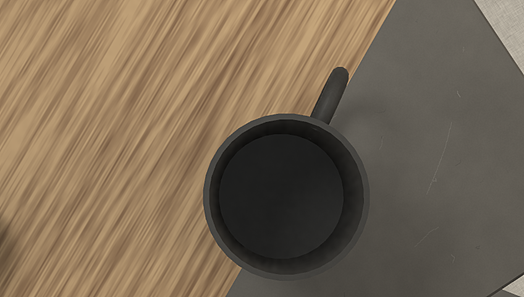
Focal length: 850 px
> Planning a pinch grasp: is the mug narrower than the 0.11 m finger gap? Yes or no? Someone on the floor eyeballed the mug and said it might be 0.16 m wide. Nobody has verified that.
yes
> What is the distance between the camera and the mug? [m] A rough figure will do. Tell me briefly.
About 0.52 m from the camera.
